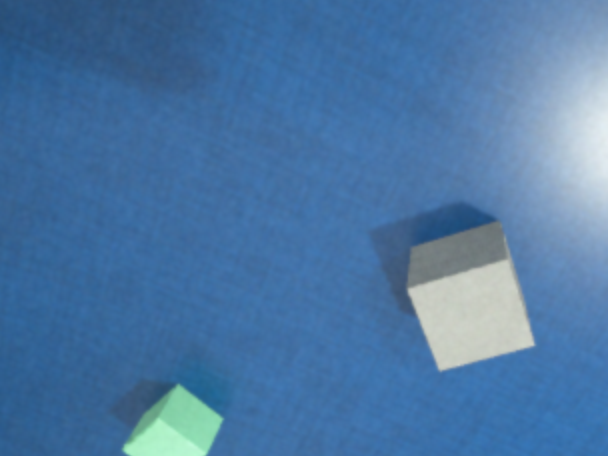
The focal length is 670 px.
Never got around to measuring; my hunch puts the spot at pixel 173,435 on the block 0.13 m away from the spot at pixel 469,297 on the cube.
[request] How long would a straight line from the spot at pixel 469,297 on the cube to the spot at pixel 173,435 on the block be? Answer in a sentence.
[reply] A straight line from the spot at pixel 469,297 on the cube to the spot at pixel 173,435 on the block would be 0.167 m long.
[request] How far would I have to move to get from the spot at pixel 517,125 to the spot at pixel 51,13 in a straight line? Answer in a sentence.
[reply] A straight line from the spot at pixel 517,125 to the spot at pixel 51,13 would be 0.193 m long.
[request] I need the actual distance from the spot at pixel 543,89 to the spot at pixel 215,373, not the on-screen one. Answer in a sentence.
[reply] Measured in 3D, the distance from the spot at pixel 543,89 to the spot at pixel 215,373 is 0.214 m.
